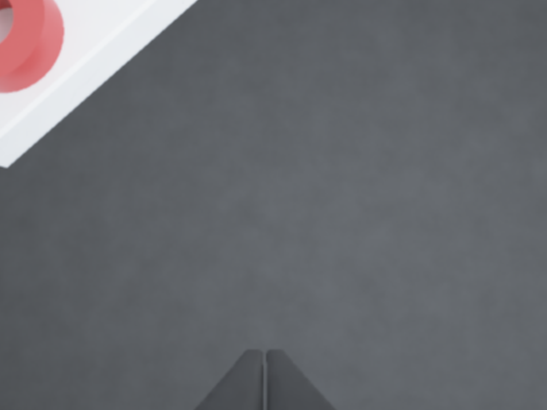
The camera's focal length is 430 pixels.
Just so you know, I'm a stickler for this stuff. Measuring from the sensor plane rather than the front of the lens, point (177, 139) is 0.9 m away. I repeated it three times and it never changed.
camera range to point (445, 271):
0.87 m
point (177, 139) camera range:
0.9 m
